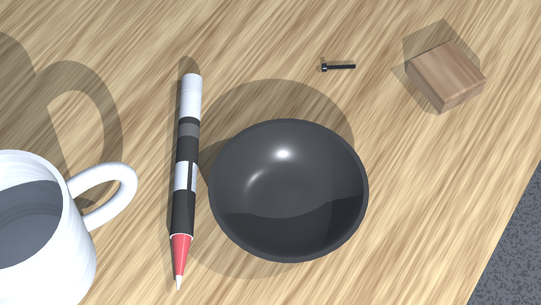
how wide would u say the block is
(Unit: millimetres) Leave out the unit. 37
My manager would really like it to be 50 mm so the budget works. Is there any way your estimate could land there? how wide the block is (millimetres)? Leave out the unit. 37
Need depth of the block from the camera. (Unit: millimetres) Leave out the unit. 492
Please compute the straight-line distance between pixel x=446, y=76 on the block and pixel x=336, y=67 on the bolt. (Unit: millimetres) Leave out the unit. 72
